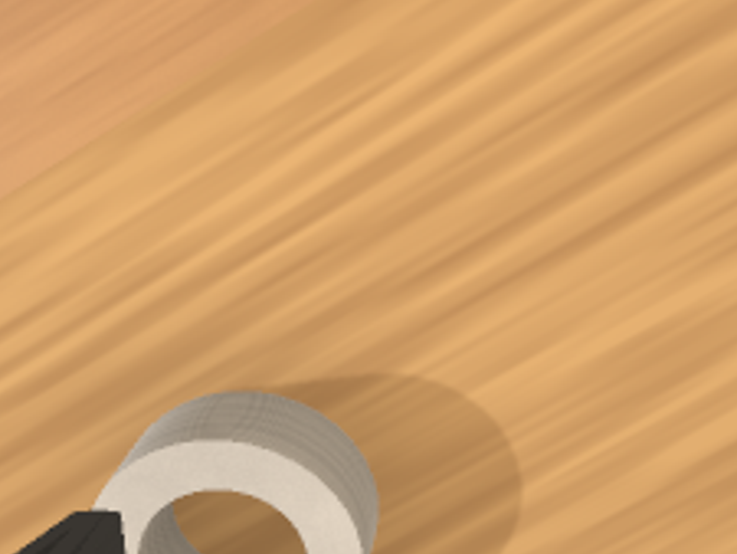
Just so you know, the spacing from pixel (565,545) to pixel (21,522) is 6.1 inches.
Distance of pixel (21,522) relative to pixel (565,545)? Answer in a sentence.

In the real scene, pixel (565,545) and pixel (21,522) are separated by 6.1 inches, point to point.

